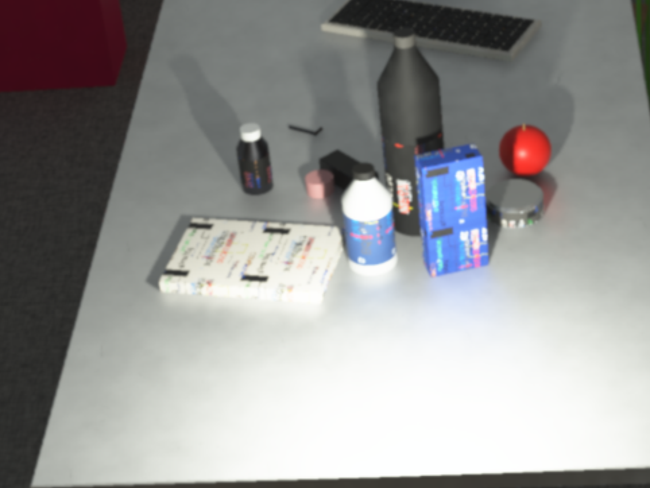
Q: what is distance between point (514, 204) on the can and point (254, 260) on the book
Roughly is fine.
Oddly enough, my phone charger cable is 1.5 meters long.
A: 0.4 meters
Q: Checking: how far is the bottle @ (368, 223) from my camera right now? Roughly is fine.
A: 2.6 meters
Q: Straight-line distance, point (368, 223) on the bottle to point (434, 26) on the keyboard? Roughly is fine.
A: 0.7 meters
